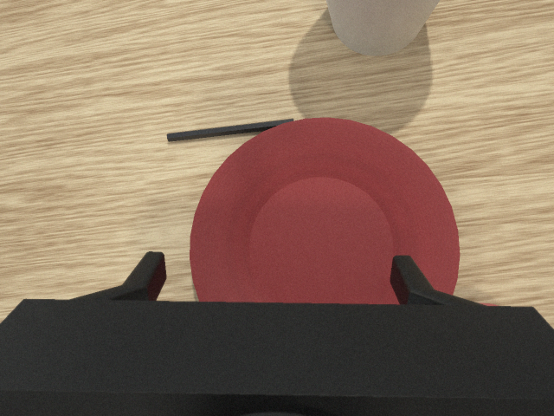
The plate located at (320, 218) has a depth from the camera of 25 centimetres.
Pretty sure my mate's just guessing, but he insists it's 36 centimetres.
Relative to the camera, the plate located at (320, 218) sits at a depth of 25 centimetres.
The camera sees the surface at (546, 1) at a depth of 26 centimetres.
